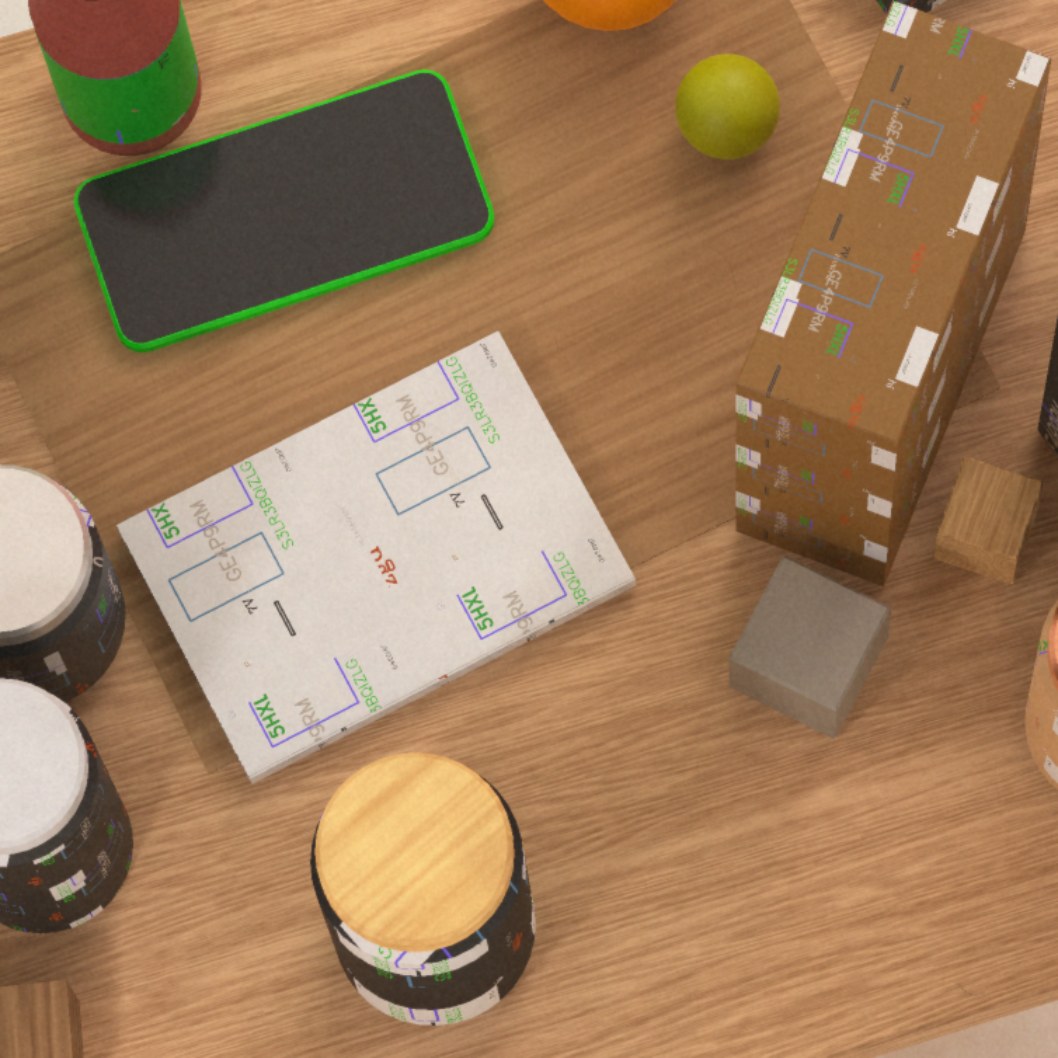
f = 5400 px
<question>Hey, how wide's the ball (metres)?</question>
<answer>0.04 m</answer>
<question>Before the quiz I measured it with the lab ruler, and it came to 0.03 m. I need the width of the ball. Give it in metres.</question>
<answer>0.03 m</answer>
